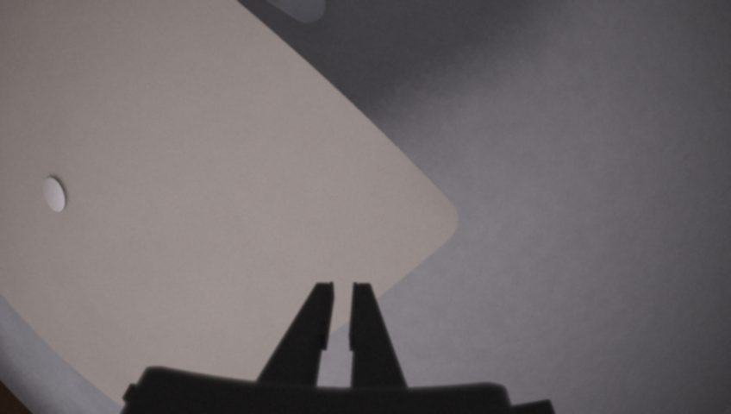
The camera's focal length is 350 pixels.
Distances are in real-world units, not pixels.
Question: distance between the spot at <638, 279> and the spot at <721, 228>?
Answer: 55.3 cm

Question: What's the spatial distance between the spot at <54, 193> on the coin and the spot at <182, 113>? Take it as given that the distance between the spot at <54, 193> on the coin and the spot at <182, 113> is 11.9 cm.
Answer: 11.9 cm

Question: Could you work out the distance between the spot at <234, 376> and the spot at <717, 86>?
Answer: 160.9 cm

